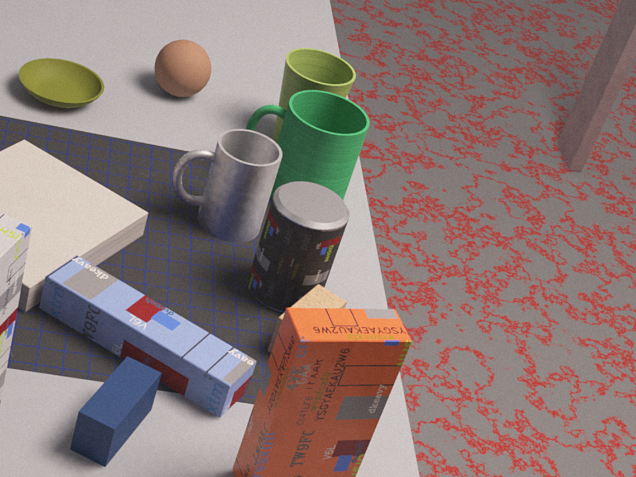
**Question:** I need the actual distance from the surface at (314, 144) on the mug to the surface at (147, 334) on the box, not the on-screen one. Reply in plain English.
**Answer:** About 32.9 cm.

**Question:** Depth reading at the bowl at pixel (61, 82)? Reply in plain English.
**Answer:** I'd estimate 143.9 cm.

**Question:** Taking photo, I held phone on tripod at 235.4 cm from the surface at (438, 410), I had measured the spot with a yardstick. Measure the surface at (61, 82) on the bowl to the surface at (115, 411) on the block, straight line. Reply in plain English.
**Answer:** I get 56.6 cm.

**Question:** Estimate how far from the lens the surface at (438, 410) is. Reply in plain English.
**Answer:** It's 235.4 cm away.

